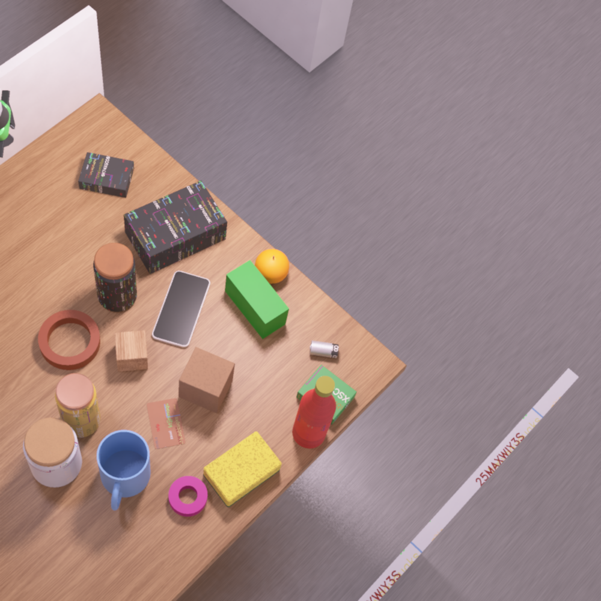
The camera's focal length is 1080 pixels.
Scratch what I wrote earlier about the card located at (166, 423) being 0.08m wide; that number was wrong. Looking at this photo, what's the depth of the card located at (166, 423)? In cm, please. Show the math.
True size ≈ 5.3 cm
Edge pixels: (151, 426), (181, 420)
Size in pixels = √((181 − 151)² + (426 − 420)²) = 31 px
Depth = focal length × true size ÷ size in pixels = 1080 × 5.3 ÷ 31 = 184.6 cm
